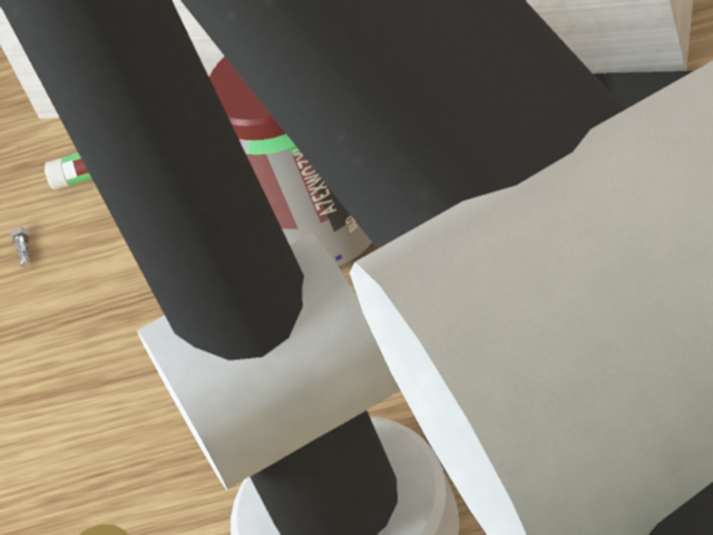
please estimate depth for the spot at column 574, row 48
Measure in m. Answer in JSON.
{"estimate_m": 1.269}
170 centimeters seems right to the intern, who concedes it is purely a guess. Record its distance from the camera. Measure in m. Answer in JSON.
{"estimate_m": 1.269}
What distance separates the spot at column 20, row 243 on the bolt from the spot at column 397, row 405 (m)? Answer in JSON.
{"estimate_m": 0.259}
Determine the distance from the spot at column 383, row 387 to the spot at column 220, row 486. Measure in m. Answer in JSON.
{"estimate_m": 0.191}
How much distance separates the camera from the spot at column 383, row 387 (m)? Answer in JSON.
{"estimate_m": 1.009}
